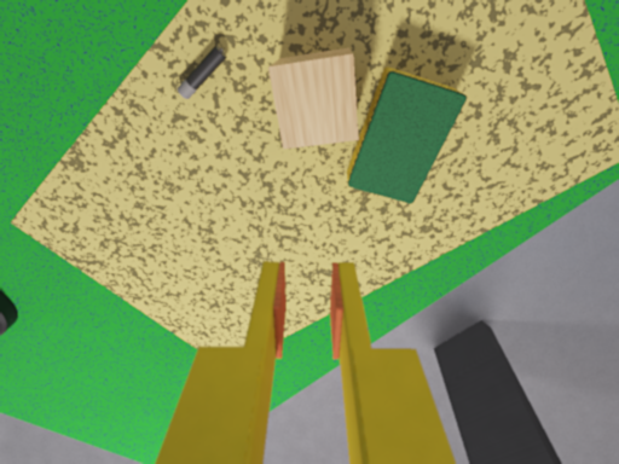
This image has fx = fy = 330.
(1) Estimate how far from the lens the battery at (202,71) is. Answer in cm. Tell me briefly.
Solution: The depth is 23.1 centimeters.
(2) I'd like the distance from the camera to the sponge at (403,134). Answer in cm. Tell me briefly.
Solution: 23.1 centimeters or so.
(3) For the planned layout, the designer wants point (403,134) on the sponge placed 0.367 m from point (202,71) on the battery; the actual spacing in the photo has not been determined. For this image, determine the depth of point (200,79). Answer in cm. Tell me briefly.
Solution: Estimated at 23.5 centimeters.
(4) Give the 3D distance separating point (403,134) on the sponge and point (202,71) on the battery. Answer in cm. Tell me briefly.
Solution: I get 14.9 centimeters.
